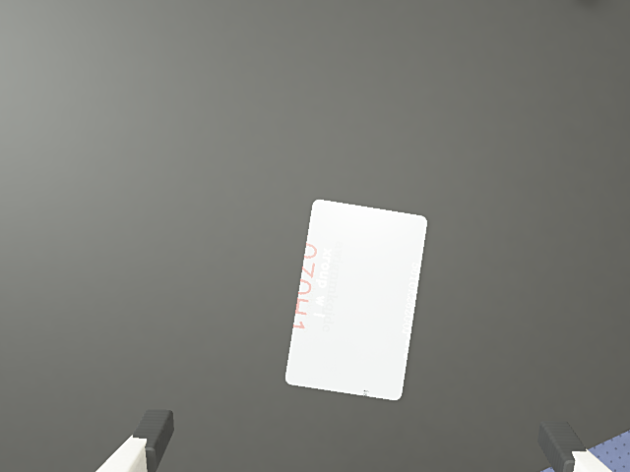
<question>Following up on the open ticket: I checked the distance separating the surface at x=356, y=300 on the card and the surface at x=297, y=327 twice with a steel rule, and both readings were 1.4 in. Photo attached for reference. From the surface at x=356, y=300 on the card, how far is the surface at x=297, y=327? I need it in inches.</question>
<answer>1.4 in</answer>
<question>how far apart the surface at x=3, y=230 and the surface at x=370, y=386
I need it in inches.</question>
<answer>8.5 in</answer>
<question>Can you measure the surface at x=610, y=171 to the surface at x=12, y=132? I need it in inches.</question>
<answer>13.1 in</answer>
